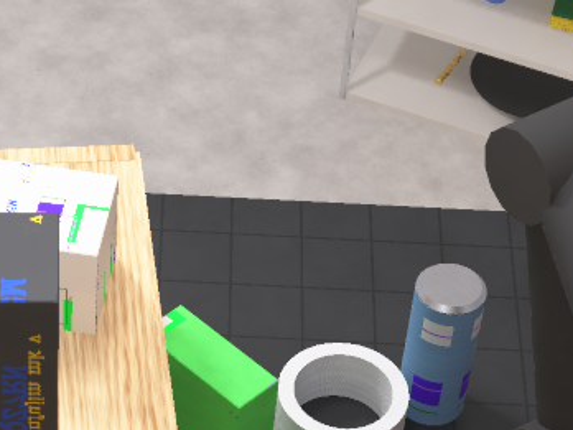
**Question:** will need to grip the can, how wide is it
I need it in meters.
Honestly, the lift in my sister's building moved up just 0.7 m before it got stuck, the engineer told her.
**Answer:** 0.05 m

